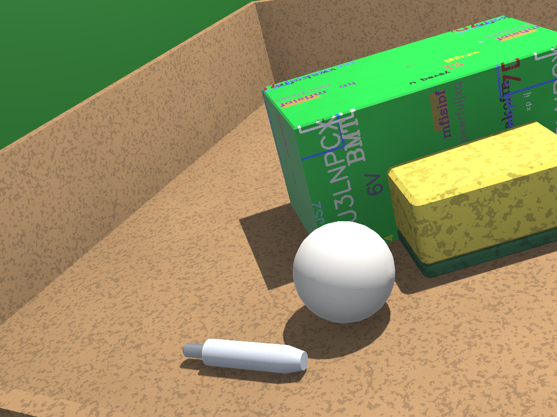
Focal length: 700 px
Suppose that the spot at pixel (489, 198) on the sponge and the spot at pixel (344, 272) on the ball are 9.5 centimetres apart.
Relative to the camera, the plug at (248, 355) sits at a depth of 35.4 centimetres.
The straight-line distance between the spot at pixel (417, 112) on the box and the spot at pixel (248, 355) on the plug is 16.9 centimetres.
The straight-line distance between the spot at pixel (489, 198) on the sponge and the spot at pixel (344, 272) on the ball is 9.5 centimetres.
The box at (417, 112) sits 40.6 centimetres from the camera.
